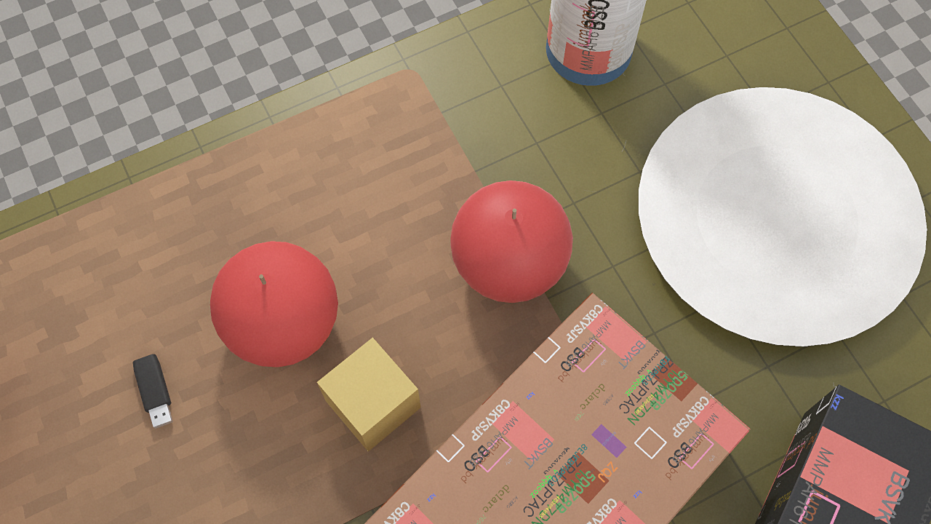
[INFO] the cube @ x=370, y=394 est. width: 1.8 inches.
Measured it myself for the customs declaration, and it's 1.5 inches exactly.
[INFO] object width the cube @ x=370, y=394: 1.5 inches.
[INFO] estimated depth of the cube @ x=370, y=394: 20.2 inches.
